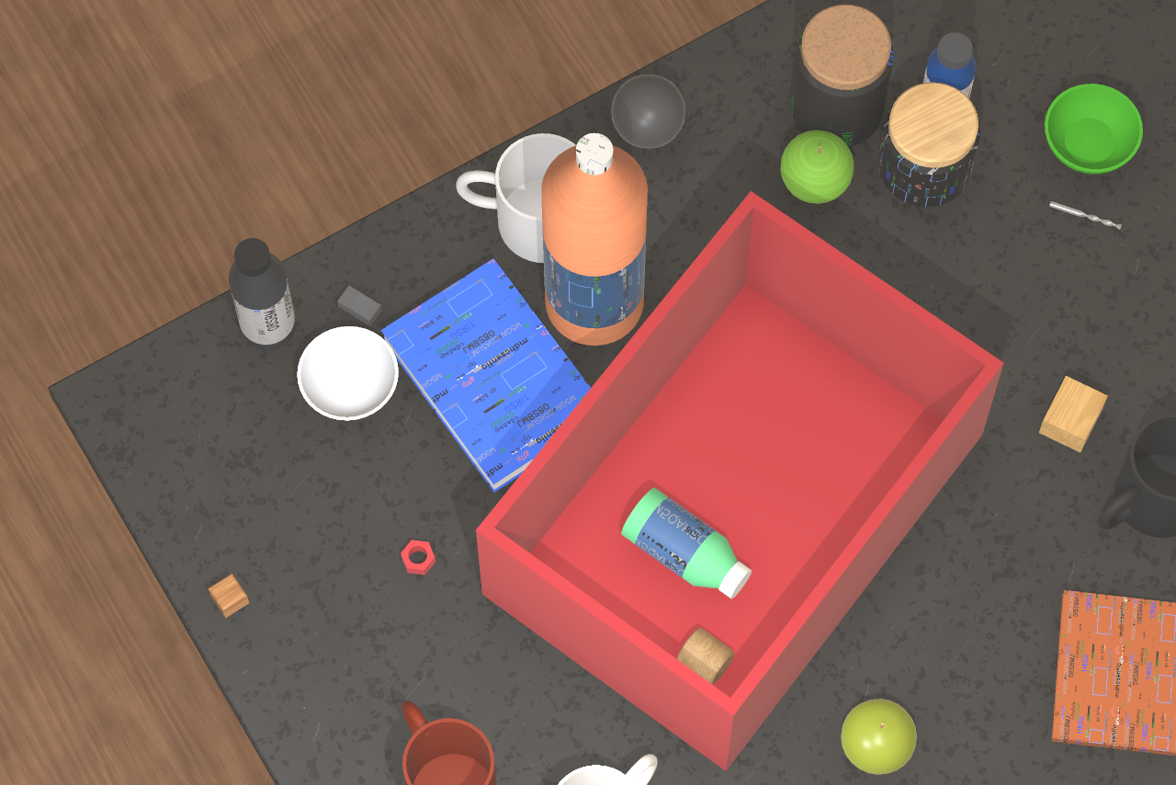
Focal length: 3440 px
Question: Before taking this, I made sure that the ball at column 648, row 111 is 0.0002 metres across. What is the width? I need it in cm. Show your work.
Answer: 0.0002 metres can't be right, so I'll go by the picture.
Depth ≈ 307.2 cm
Opposite edges: (612, 111), (684, 111)
Apparent size = 684 - 612 = 72 px
Actual size = depth * apparent size / focal length = 307.2 * 72 / 3440 = 6.4 cm
